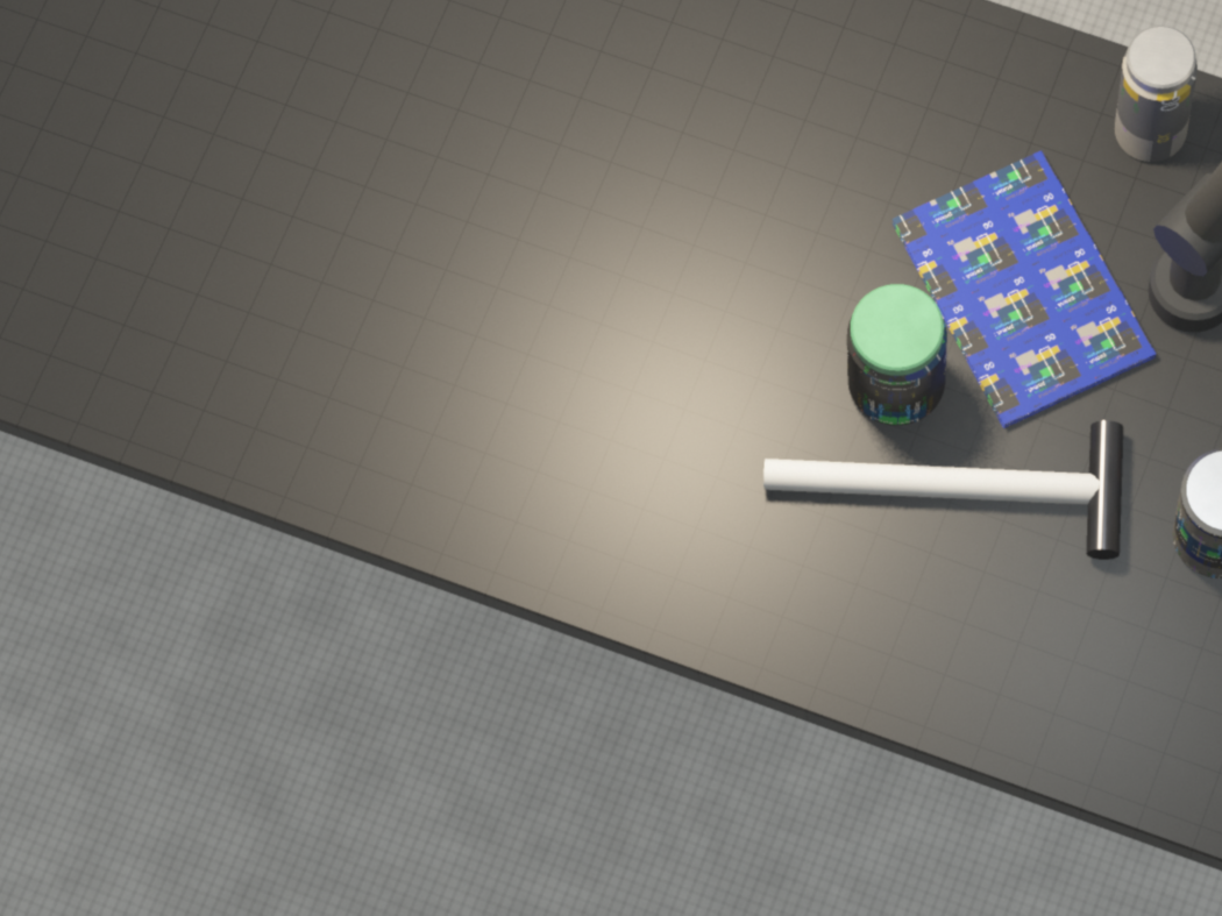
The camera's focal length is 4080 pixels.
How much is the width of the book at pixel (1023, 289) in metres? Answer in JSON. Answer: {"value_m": 0.14}
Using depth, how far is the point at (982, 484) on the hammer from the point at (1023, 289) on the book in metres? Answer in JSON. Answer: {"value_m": 0.18}
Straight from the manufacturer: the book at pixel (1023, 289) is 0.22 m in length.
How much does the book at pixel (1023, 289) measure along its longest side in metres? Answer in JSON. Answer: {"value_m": 0.22}
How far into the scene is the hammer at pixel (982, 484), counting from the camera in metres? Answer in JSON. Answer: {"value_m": 3.54}
